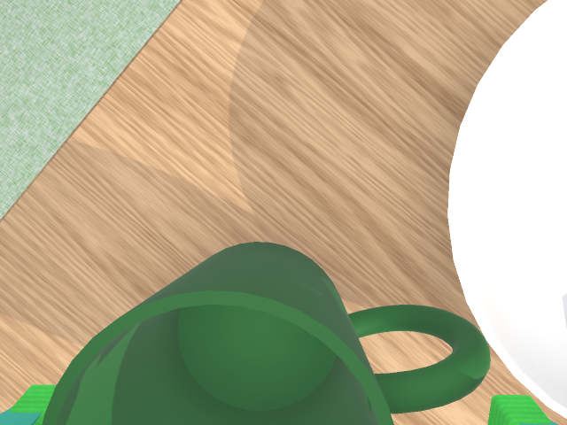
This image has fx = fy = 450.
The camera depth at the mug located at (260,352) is 204 mm.
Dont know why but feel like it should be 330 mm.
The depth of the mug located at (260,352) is 204 mm.
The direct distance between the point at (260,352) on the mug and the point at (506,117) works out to 144 mm.
